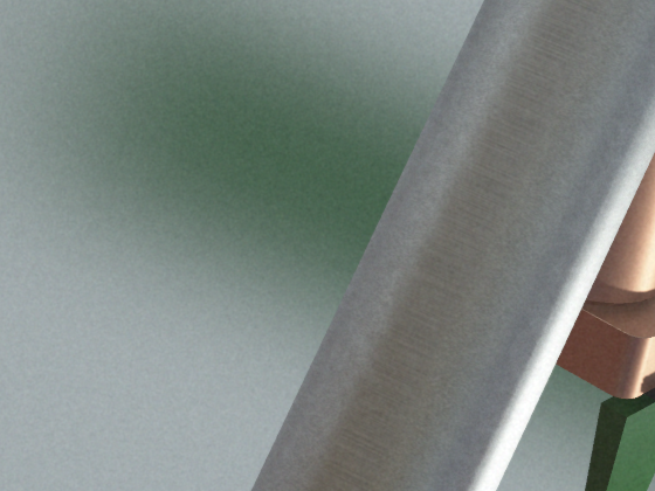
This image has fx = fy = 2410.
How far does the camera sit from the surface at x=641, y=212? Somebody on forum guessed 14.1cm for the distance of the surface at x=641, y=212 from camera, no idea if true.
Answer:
79.7cm
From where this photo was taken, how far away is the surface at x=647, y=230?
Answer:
80.2cm
